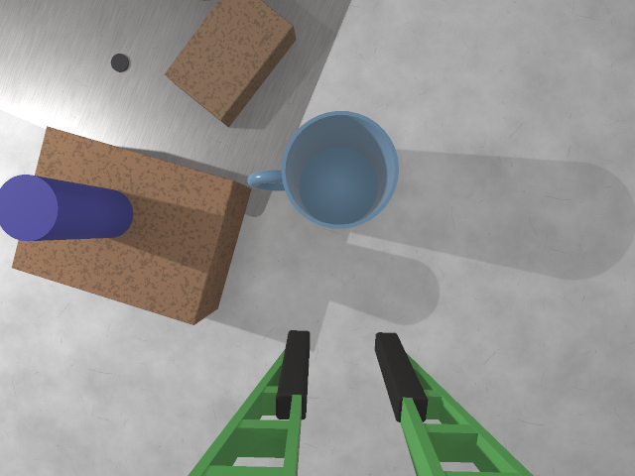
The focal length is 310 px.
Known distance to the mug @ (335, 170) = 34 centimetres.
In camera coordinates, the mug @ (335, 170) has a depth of 34 centimetres.
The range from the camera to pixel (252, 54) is 32 centimetres.
